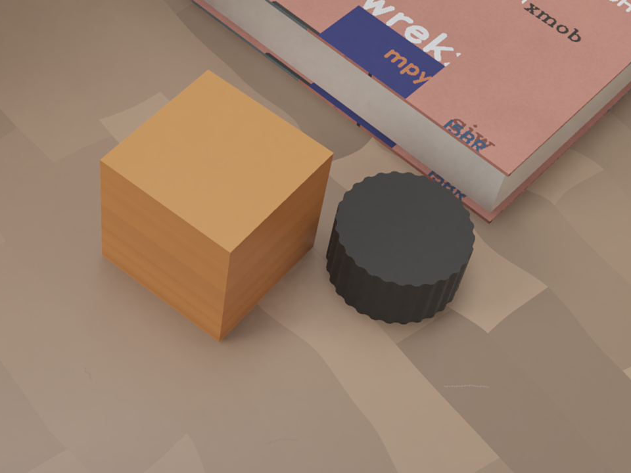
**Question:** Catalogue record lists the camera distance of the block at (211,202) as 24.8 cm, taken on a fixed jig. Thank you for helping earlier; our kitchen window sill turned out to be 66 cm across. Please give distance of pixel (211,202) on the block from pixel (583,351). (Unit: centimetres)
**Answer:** approximately 9.1 cm

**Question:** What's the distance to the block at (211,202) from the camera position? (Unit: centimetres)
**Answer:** 24.8 cm

